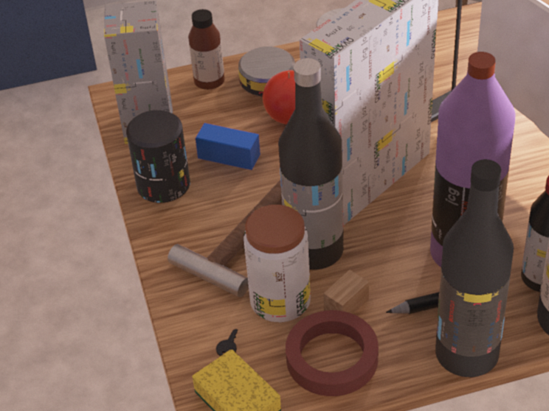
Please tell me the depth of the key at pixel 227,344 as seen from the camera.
1.42 m

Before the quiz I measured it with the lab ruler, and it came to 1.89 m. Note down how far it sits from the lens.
1.89 m

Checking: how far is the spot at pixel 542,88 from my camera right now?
2 m

